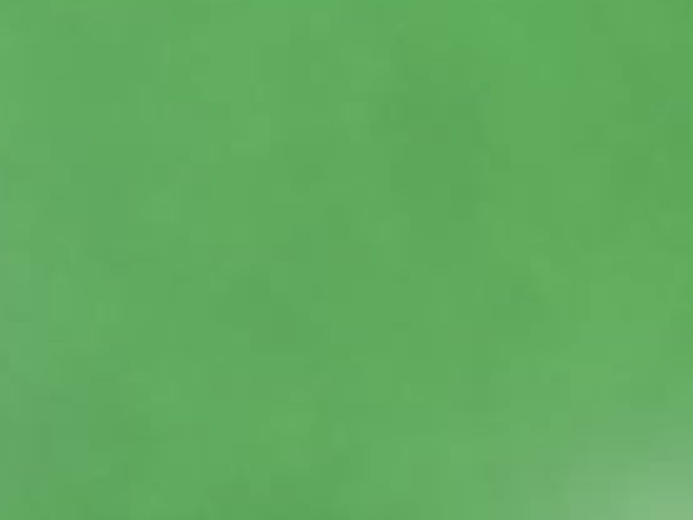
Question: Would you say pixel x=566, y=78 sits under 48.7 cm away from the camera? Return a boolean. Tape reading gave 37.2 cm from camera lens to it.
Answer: true

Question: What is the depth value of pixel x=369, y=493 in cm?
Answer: 30.3 cm

